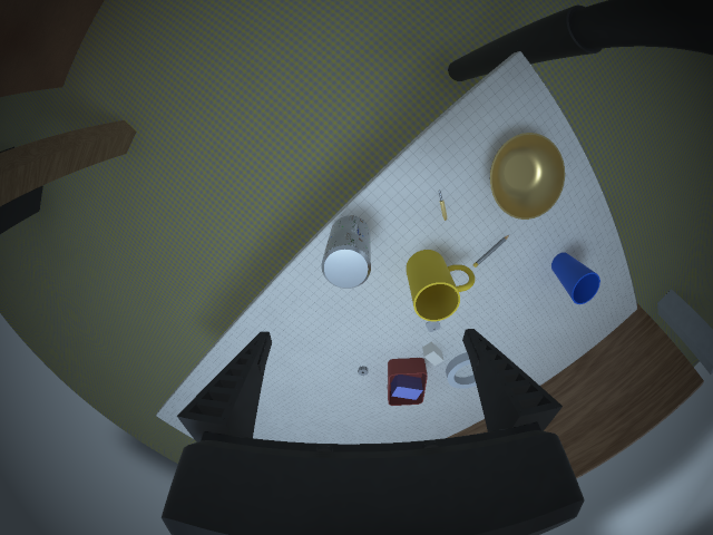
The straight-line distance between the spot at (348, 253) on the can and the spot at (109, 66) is 66 inches.
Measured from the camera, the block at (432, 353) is 23.3 inches away.
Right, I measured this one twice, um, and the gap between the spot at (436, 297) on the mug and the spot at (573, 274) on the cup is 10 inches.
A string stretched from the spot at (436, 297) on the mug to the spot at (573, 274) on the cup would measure 10 inches.
